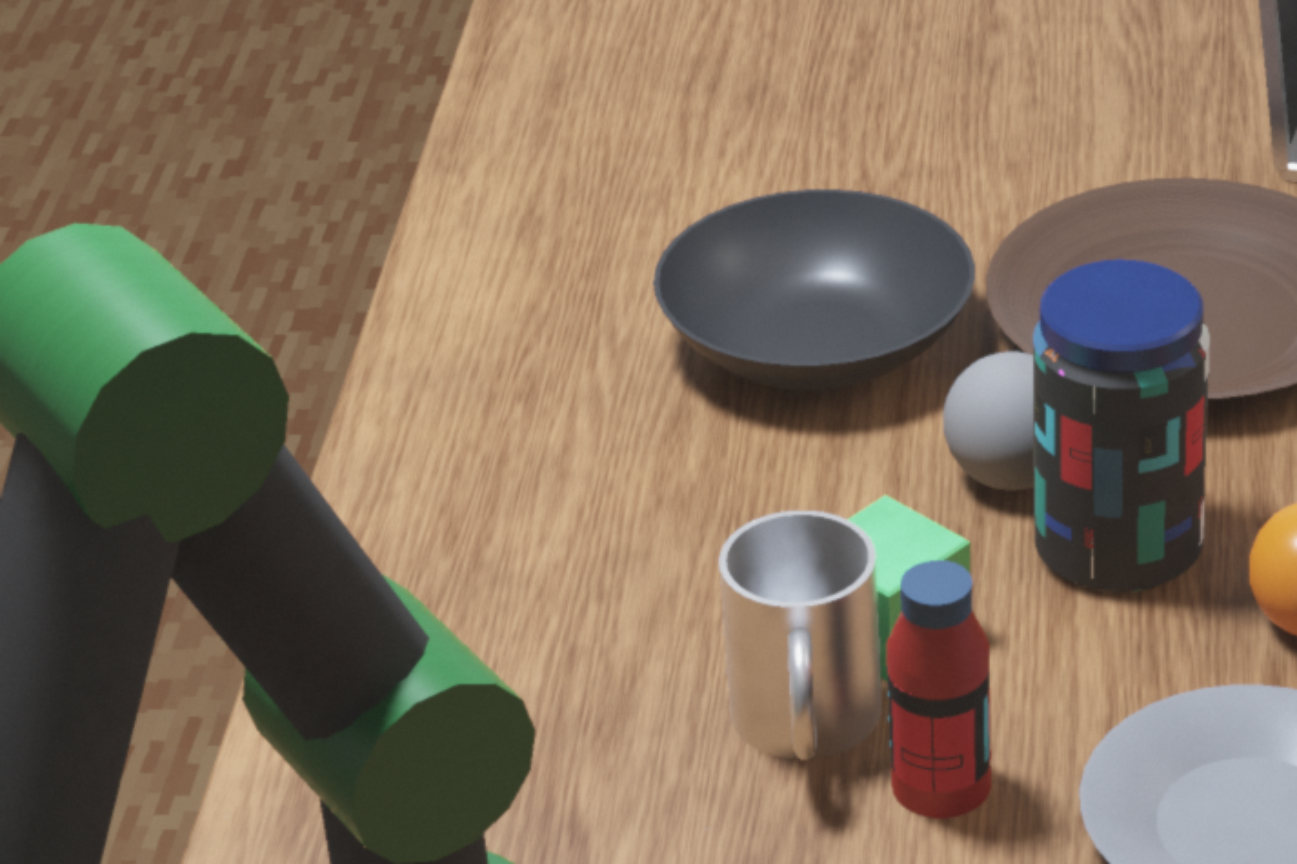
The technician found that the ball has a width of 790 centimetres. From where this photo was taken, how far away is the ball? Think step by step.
790 centimetres can't be right, so I'll go by the picture.
Physical span ~ 4.5 cm
Endpoints: (943, 421), (1032, 421)
Apparent span = 1032 - 943 = 89 px
Focal length ~ 3460 px
Depth = focal length * physical span / apparent span = 3460 * 4.5 / 89 = 174.9 cm
